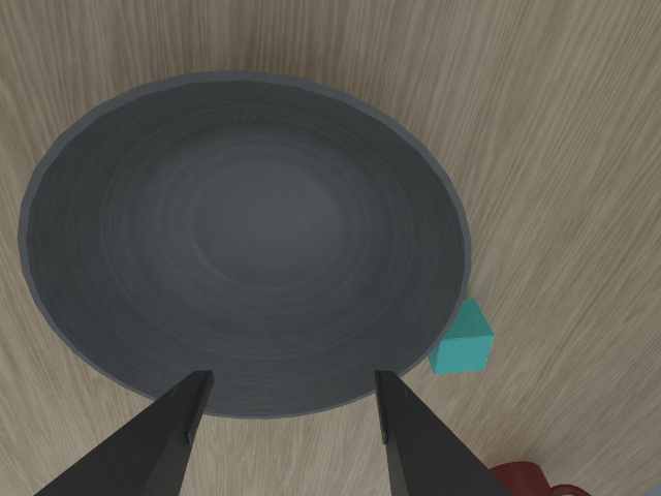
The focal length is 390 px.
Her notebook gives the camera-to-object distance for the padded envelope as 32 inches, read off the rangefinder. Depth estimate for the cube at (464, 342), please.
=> about 9.5 inches
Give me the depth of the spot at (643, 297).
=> about 11 inches
